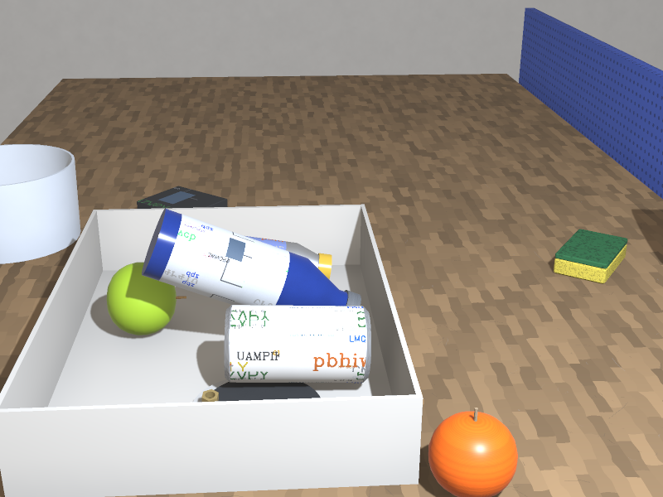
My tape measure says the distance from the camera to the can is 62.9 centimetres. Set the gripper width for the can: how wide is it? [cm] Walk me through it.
Depth ≈ 62.9 cm (as stated)
Edges: (297, 306), (297, 382)
Size in the image = 382 - 306 = 76 px
Focal length ≈ 890 px
Real size = depth * size in the image / focal length = 62.9 * 76 / 890 = 5.4 cm
